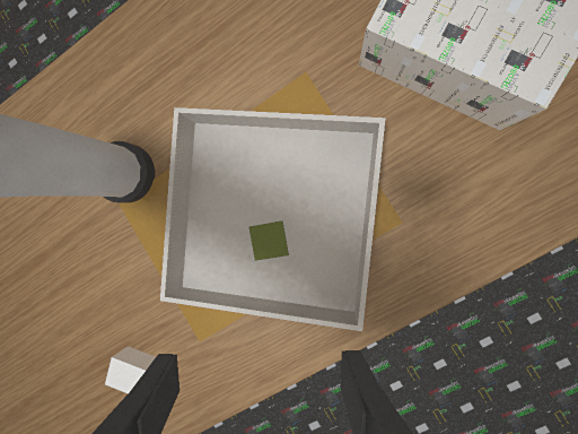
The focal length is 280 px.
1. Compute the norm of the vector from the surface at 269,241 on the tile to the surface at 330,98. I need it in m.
0.213 metres
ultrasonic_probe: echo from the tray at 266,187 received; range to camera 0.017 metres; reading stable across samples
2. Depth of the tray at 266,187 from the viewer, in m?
I think there's been a mix-up: it looks like 0.396 metres, not 0.017 metres.
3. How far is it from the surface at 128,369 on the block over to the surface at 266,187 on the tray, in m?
0.329 metres
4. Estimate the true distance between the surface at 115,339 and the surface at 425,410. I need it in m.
1.331 metres
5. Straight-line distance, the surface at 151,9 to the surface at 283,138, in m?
0.281 metres
